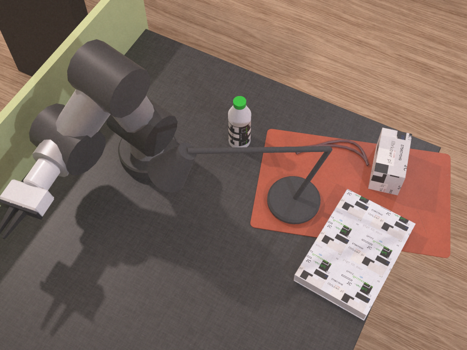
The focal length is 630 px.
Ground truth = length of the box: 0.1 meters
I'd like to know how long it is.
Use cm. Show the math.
Physical span = 10.0 cm (as stated)
There's nothing to calculate: the length is 10.0 cm.
